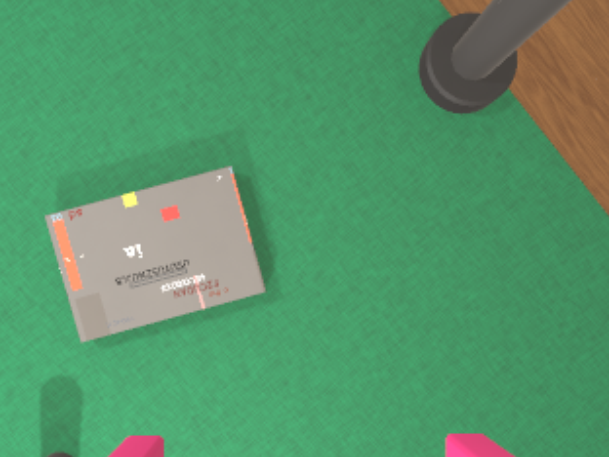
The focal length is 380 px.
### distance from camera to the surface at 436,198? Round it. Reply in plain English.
The depth is 40 cm.

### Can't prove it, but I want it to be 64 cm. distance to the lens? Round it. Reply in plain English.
Somewhere near 40 cm.

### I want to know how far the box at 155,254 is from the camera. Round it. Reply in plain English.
About 34 cm.

